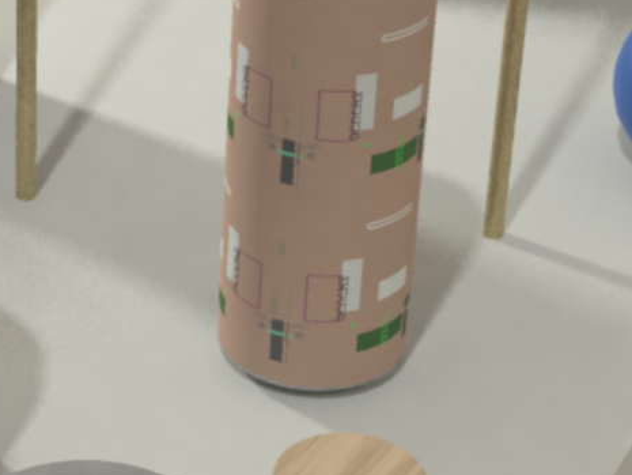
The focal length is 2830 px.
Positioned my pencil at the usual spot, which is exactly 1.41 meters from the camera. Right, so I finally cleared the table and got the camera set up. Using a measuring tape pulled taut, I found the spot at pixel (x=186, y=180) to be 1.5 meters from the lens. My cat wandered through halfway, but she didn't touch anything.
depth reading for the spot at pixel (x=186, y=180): 1.5 meters
